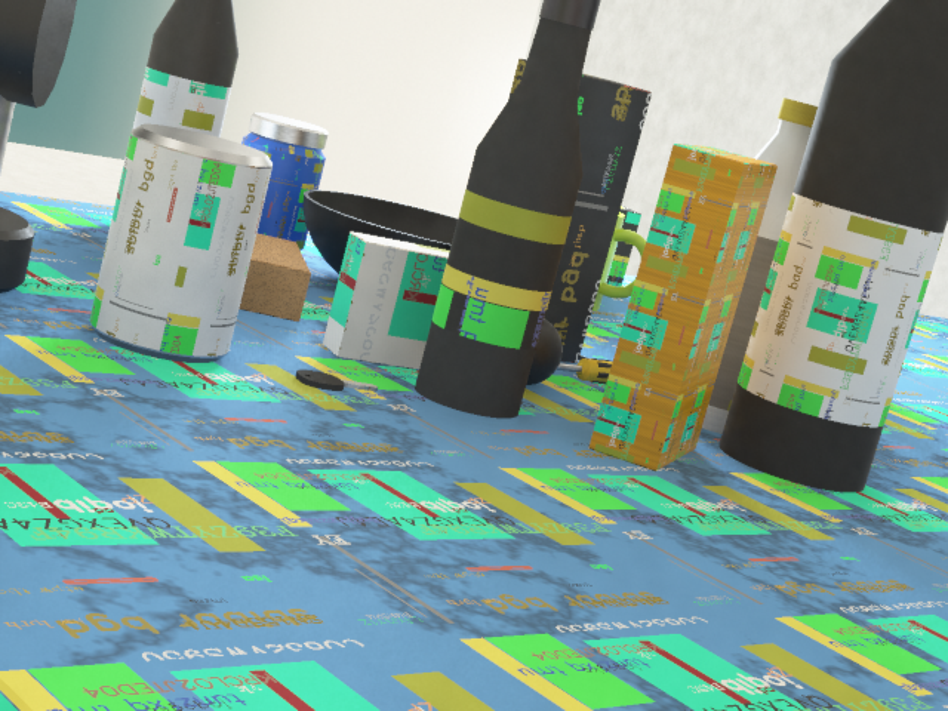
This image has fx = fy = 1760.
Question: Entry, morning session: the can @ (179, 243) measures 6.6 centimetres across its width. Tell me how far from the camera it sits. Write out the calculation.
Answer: Real span ≈ 6.6 cm (from the question)
Edge pixels: (110, 229), (249, 261)
Span in the image = √((249 − 110)² + (261 − 229)²) = 143 px
Distance = focal length × real span / span in the image = 1760 × 6.6 / 143 = 81.2 cm
